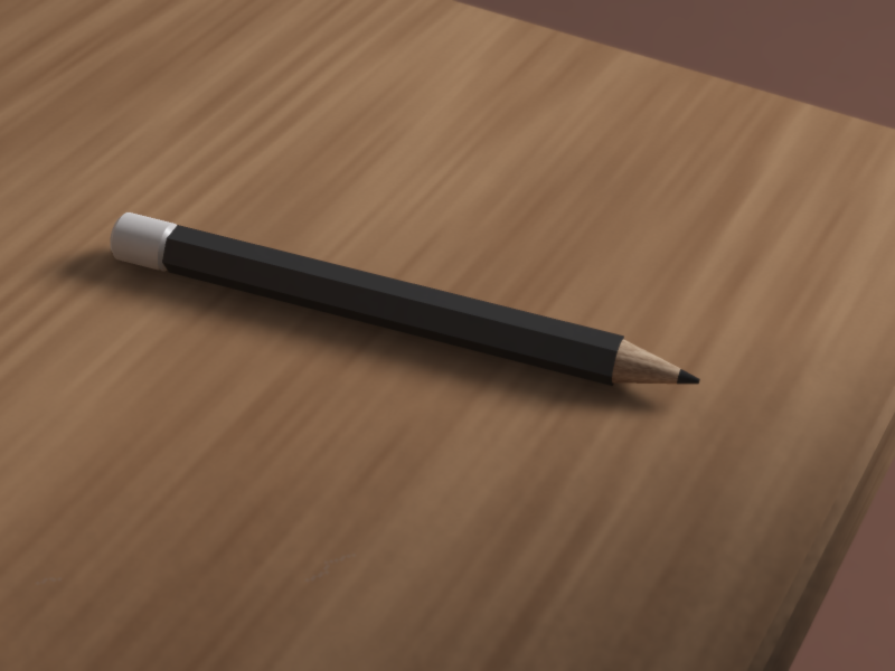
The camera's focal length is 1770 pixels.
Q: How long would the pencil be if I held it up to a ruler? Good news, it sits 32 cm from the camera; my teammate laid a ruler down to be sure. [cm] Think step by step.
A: Depth = 32.0 cm (from the question)
Edge pixels: (111, 234), (699, 381)
Span in the image = sqrt((699 - 111)^2 + (381 - 234)^2) = 606 px
Actual span = depth * span in the image / focal length = 32.0 * 606 / 1770 = 11.0 cm
